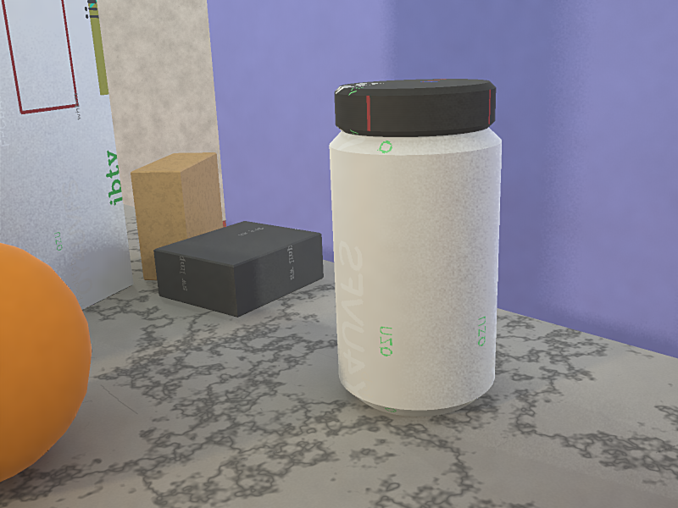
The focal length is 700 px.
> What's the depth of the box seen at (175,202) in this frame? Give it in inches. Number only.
15.5
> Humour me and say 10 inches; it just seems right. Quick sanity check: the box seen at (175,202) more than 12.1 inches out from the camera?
yes
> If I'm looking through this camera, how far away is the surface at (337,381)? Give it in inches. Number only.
11
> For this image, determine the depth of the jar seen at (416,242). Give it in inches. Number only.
8.9
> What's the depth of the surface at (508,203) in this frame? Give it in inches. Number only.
20.5
